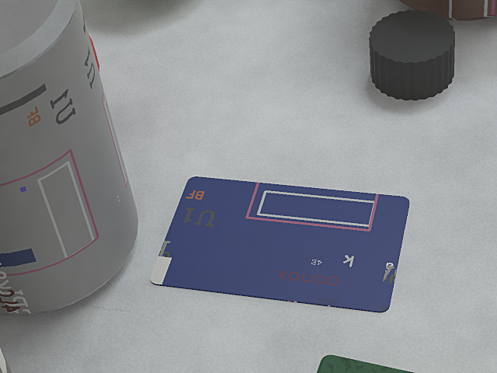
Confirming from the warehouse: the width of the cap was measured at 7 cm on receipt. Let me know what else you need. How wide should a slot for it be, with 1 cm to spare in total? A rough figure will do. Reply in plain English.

Going by the figure you gave, it's 8 cm.

